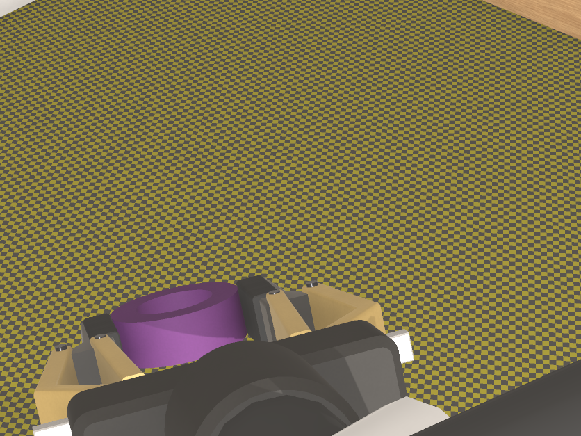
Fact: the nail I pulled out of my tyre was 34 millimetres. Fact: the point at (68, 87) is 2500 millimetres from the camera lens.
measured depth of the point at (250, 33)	2638 millimetres
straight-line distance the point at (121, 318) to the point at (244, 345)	127 millimetres
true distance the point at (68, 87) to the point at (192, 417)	2220 millimetres
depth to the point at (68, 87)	2500 millimetres
